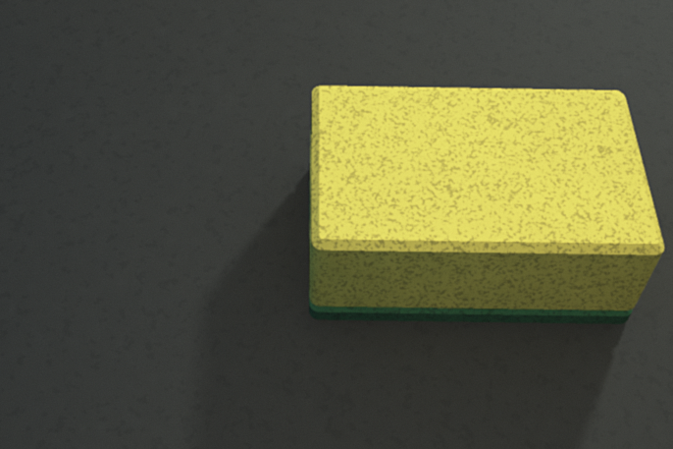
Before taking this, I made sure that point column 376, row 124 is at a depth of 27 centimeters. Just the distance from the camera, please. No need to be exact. 27 centimeters
